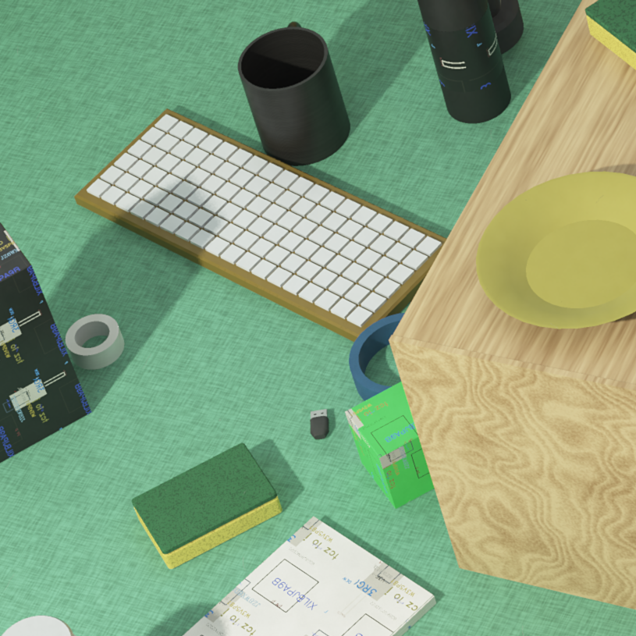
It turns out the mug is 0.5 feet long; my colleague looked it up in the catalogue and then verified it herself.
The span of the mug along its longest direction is 0.5 feet.
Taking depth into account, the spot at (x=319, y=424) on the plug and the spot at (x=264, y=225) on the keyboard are 1 foot apart.
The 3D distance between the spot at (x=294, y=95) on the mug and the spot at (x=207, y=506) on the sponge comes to 1.7 feet.
